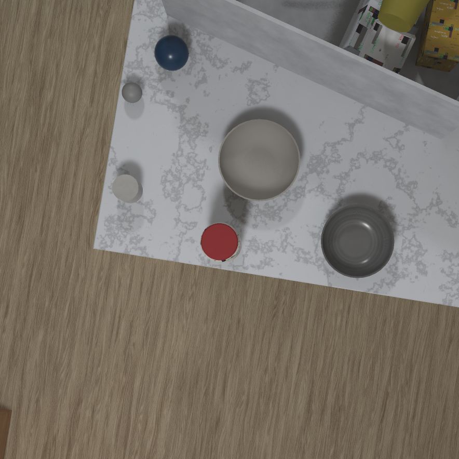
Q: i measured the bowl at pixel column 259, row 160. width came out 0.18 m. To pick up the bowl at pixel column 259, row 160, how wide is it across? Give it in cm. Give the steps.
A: Actual size = 18.0 cm (your figure)
Answer: 18.0 cm
